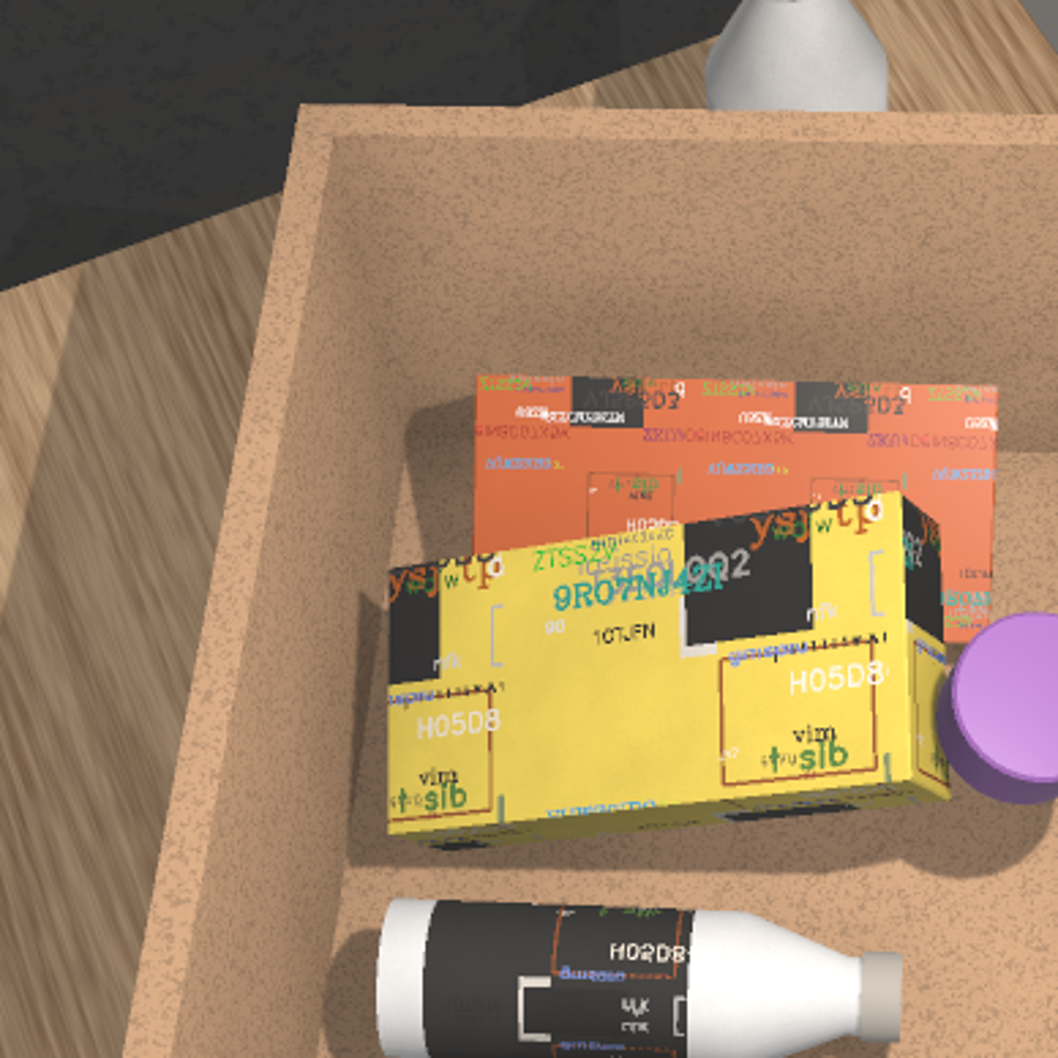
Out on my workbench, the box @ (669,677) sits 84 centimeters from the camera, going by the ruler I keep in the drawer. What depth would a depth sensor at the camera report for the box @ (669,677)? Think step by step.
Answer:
Distance from the camera ≈ 84.0 cm (given)
No estimate is needed, so the answer is 84.0 cm.
